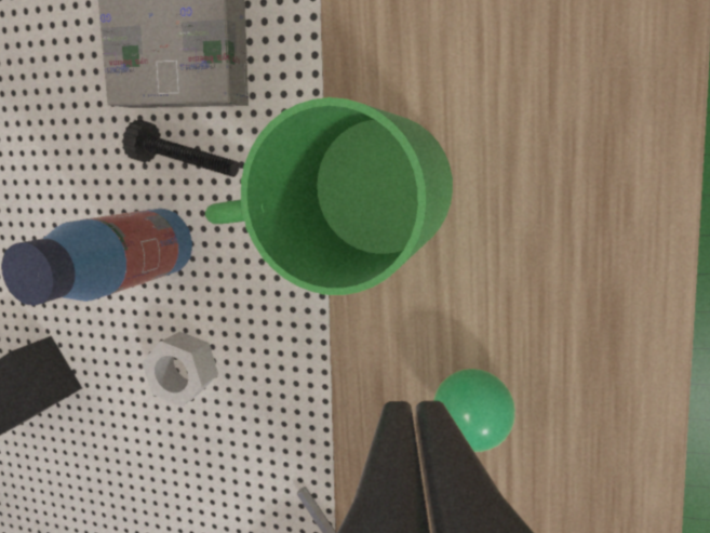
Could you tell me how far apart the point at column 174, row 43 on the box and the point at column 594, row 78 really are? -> ~0.216 meters.
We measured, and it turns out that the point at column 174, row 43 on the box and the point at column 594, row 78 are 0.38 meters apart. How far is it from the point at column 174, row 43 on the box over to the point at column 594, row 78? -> 0.38 meters.
